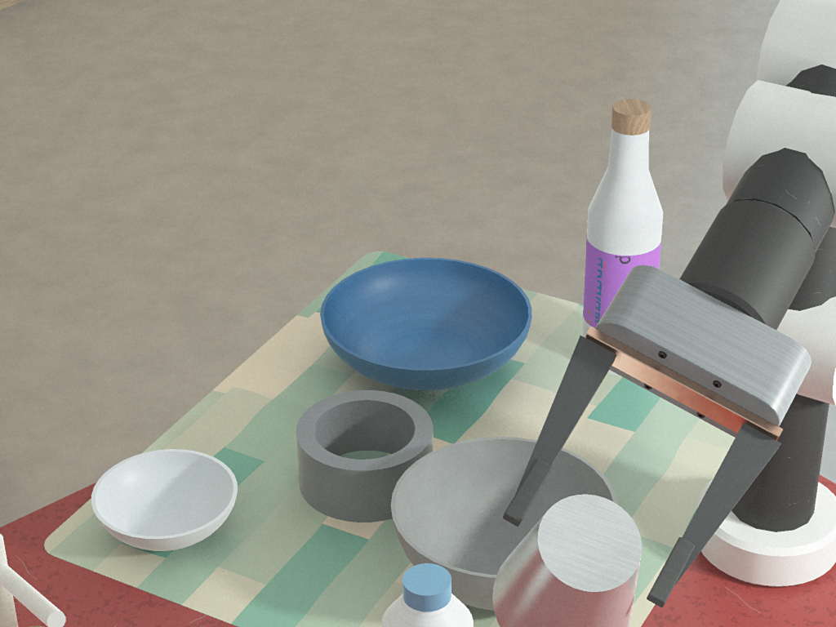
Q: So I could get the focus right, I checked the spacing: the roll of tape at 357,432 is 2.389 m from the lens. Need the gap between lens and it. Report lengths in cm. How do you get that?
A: Depth = 238.9 cm (from the question)
There's nothing to calculate: the depth is 238.9 cm.
